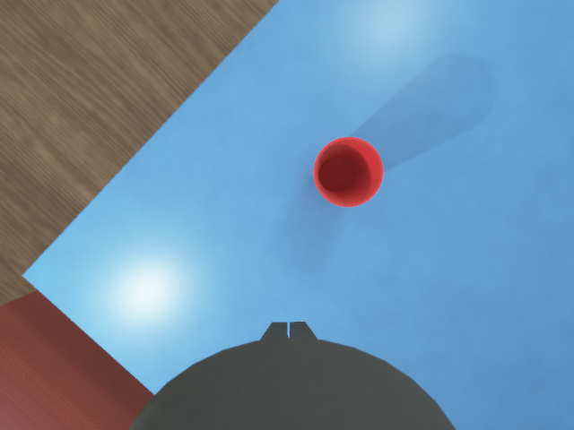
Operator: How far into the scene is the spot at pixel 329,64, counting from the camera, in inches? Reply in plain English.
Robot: The depth of the spot at pixel 329,64 is 19.4 inches.
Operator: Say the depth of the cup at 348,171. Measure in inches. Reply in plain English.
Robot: The camera depth at the cup at 348,171 is 19.8 inches.
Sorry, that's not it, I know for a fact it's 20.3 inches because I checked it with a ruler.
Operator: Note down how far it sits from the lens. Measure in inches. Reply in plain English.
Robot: The camera sees the cup at 348,171 at a depth of 20.3 inches.
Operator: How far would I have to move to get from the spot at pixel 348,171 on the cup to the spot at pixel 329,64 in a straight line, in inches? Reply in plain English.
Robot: The Euclidean distance from the spot at pixel 348,171 on the cup to the spot at pixel 329,64 measures 5.9 inches.
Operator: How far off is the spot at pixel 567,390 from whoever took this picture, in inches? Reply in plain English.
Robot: In camera coordinates, the spot at pixel 567,390 has a depth of 21.6 inches.
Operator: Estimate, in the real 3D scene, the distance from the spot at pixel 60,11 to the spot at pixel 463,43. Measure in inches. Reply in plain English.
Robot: The Euclidean distance from the spot at pixel 60,11 to the spot at pixel 463,43 measures 47.8 inches.
